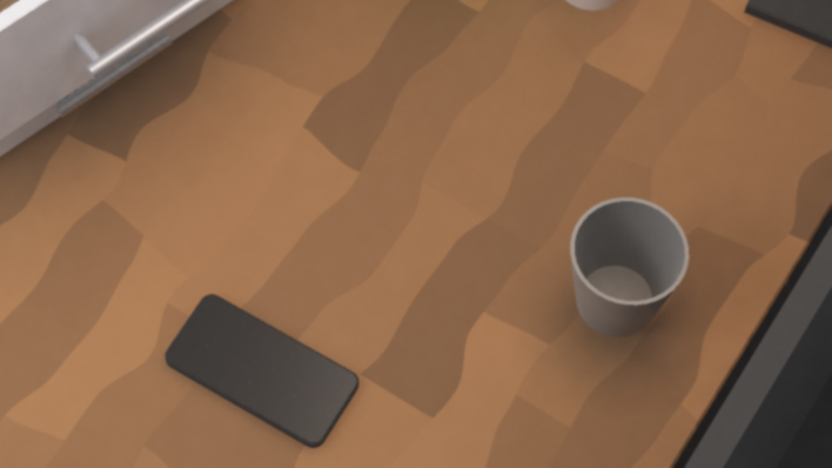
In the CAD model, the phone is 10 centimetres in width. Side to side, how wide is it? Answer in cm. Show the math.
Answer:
True size = 10.0 cm (from the question)
There's nothing to calculate: the width is 10.0 cm.
